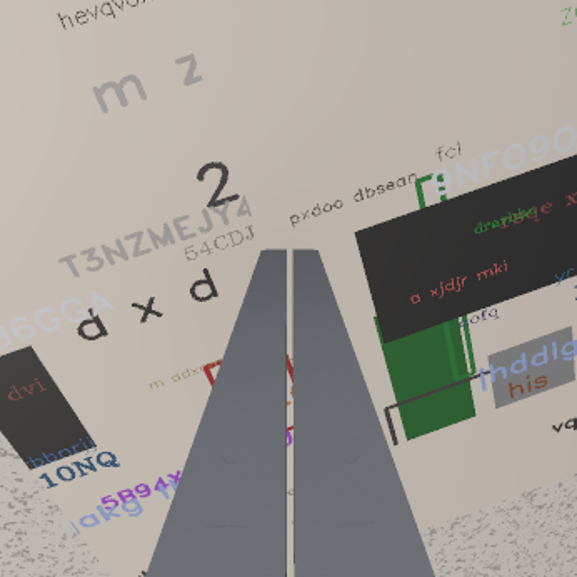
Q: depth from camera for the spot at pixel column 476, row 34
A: 12.7 cm
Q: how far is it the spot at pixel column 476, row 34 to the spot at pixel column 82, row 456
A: 11.5 cm
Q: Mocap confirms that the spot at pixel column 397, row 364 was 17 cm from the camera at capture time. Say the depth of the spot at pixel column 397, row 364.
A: 17 cm
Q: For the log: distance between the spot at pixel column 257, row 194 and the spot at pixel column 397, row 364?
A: 5.5 cm
